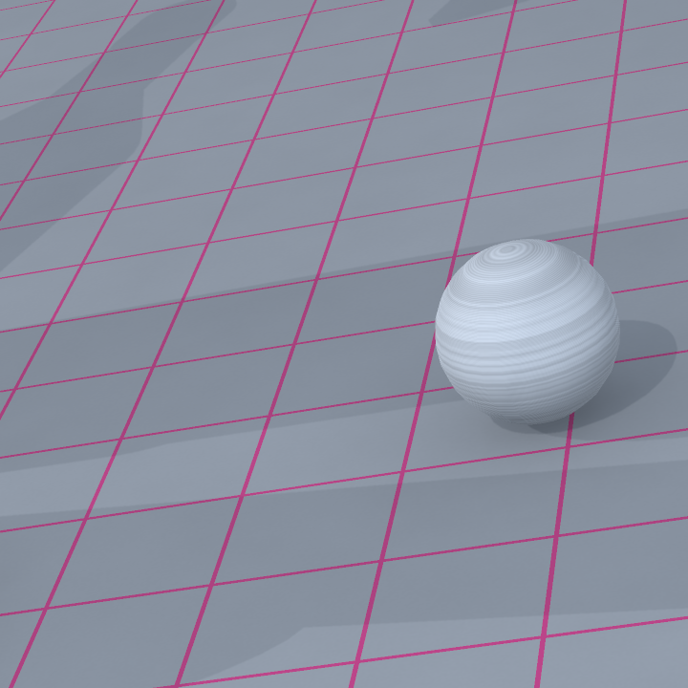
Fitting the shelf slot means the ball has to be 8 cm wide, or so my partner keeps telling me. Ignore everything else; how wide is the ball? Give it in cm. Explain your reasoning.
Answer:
Depth ≈ 54.7 cm
Edges: (436, 331), (619, 331)
Span in the image = 619 - 436 = 183 px
Focal length ≈ 2580 px
Real span = depth × span in the image / focal length = 54.7 × 183 / 2580 = 3.9 cm
